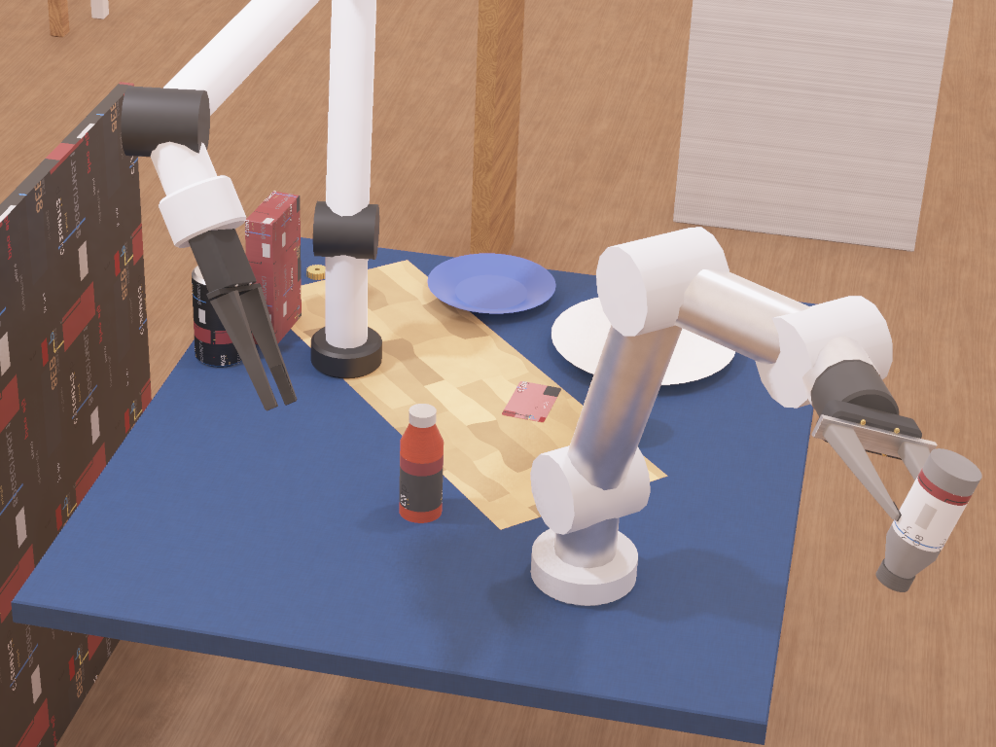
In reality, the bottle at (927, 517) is 0.04 meters wide.
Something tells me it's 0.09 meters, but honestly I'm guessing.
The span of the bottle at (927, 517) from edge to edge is 0.04 meters.
